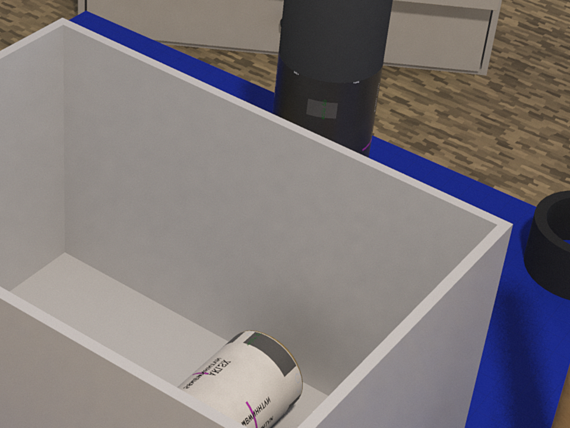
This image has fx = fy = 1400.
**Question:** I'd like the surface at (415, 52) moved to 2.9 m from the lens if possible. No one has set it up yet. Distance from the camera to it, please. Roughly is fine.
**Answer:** 2.66 m

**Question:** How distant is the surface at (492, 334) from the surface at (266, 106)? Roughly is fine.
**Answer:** 0.37 m

